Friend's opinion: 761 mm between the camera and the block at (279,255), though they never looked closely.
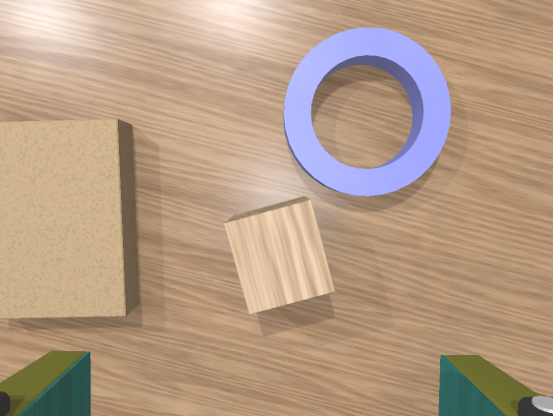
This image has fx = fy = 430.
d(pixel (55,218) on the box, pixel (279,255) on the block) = 154 mm
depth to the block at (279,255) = 260 mm
